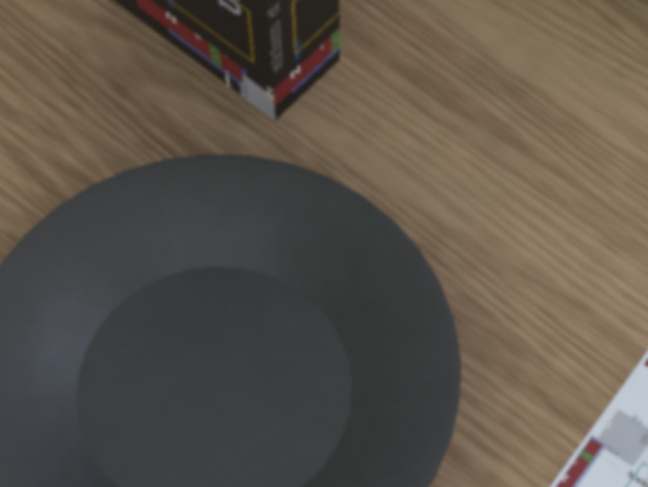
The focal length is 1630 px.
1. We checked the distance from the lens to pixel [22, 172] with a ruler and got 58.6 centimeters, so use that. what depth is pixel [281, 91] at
58.3 centimeters
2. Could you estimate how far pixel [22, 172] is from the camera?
58.6 centimeters
